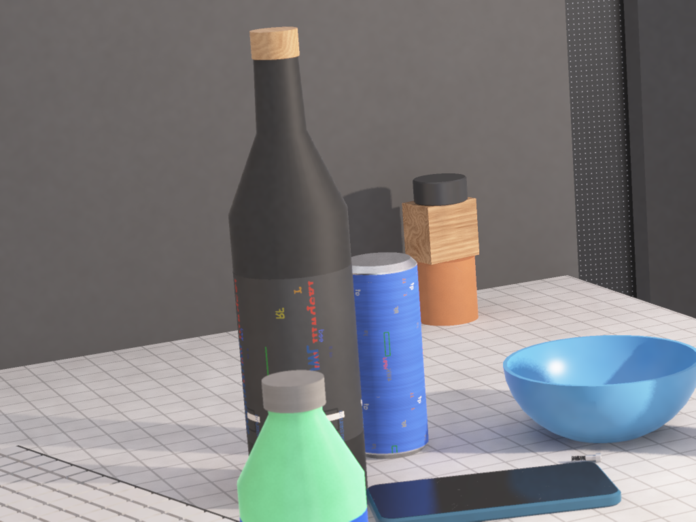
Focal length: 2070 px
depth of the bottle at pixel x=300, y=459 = 977 mm.
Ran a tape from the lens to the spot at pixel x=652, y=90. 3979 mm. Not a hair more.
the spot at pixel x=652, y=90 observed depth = 3979 mm.
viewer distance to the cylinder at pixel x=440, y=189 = 1745 mm.
